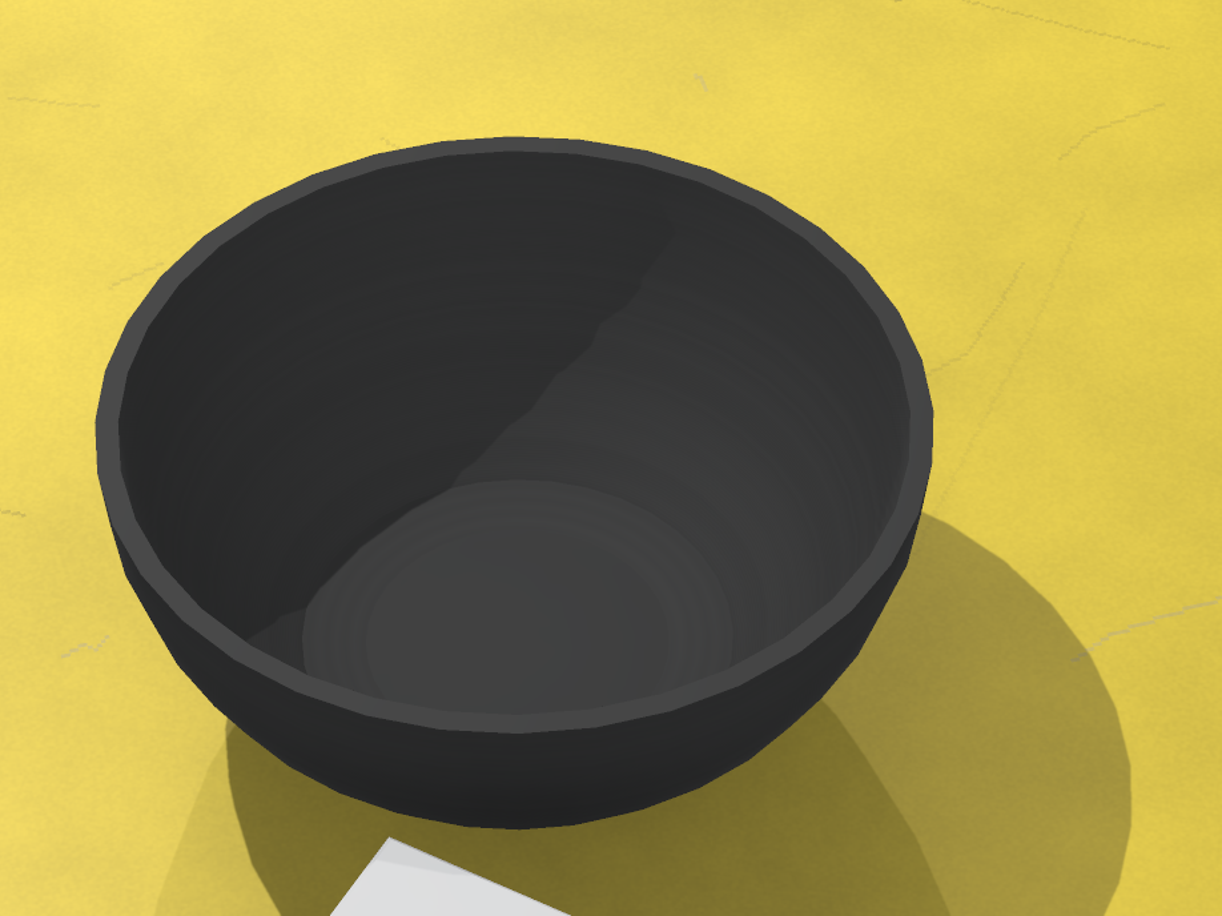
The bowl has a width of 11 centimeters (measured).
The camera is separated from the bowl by 68.1 centimeters.
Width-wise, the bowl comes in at 11 centimeters.
